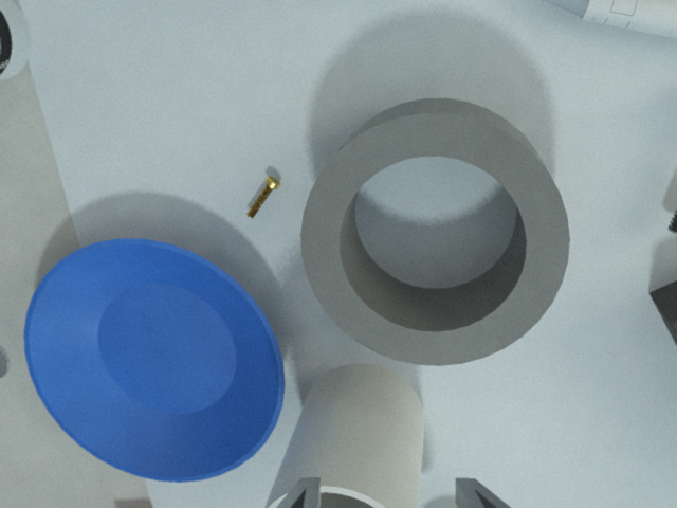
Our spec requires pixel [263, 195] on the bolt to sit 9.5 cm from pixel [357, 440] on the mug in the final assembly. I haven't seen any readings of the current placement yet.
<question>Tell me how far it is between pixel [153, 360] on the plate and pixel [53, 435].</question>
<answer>It's about 9.3 cm.</answer>
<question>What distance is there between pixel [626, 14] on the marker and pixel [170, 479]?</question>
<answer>Somewhere around 31.8 cm.</answer>
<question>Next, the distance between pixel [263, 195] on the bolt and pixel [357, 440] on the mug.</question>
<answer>They're about 12.2 cm apart.</answer>
